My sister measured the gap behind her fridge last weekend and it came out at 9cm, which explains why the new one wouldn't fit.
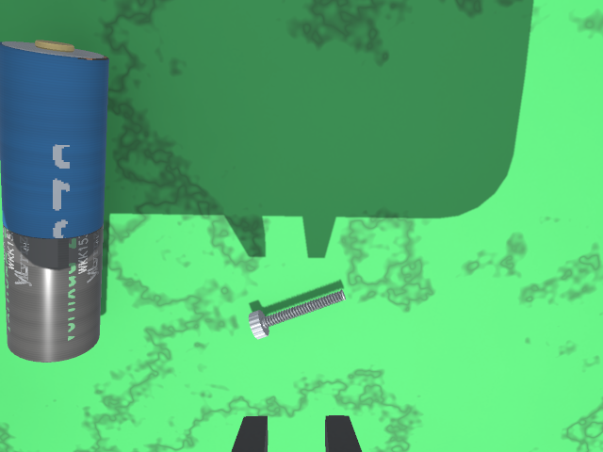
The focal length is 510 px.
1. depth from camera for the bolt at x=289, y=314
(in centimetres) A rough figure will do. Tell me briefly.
About 13cm from the camera.
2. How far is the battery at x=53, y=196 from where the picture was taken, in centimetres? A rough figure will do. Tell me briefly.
11cm, roughly.
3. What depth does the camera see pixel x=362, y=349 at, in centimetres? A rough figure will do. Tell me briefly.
Somewhere near 14cm.
